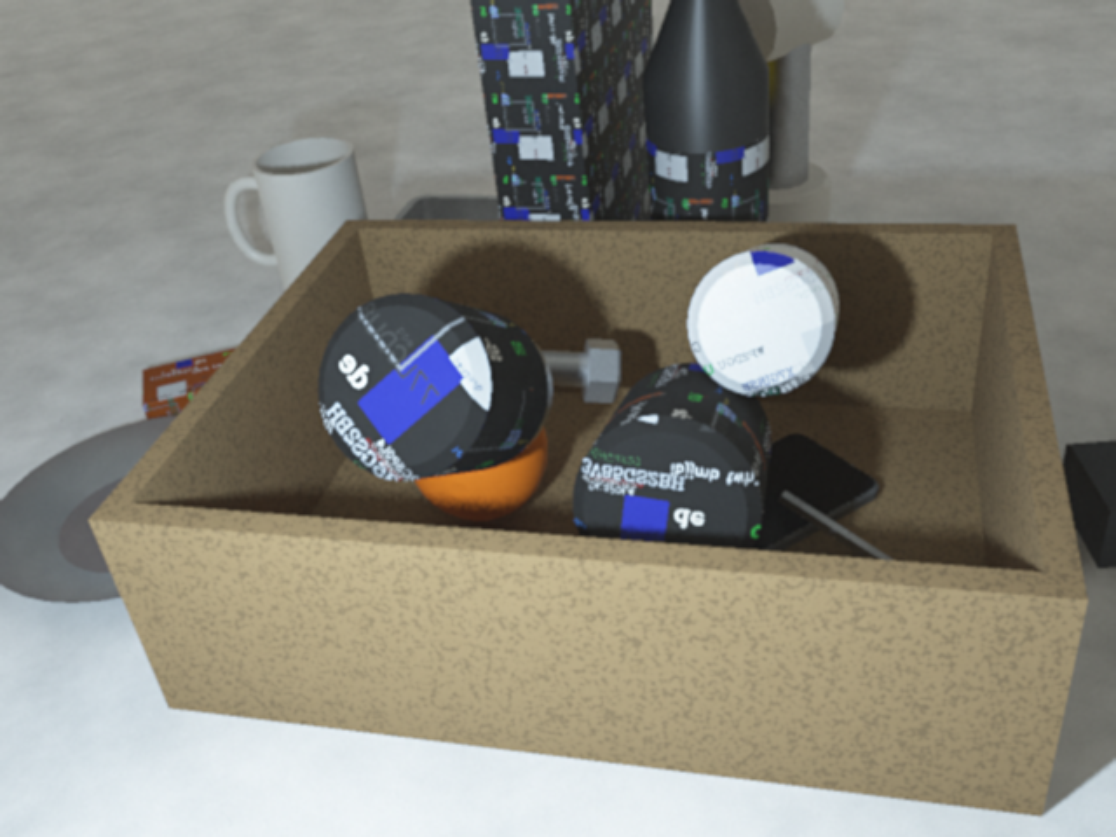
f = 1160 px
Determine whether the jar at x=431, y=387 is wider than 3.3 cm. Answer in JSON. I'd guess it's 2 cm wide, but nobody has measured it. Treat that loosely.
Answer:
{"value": true}
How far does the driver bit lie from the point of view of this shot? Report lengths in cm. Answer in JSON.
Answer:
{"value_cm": 60.3}
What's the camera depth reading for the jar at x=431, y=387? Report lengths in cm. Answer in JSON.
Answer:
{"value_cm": 49.7}
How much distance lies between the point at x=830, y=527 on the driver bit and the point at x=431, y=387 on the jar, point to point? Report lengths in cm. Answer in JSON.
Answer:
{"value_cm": 23.4}
